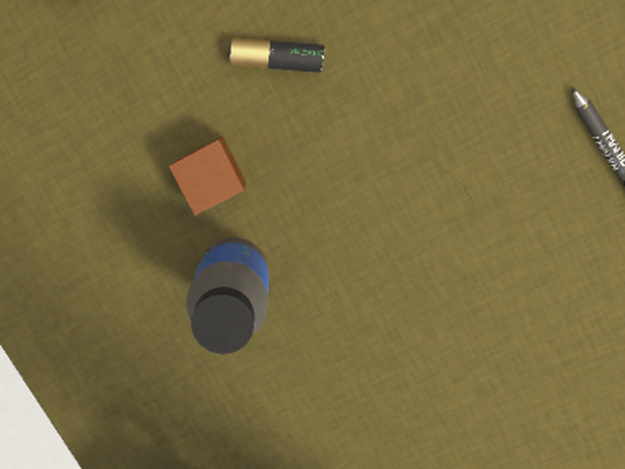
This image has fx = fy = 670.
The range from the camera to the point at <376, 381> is 43.2cm.
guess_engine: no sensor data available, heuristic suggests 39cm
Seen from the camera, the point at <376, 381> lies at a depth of 43.2cm.
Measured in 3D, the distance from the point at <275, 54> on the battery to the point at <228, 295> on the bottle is 14cm.
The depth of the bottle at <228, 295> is 31.2cm.
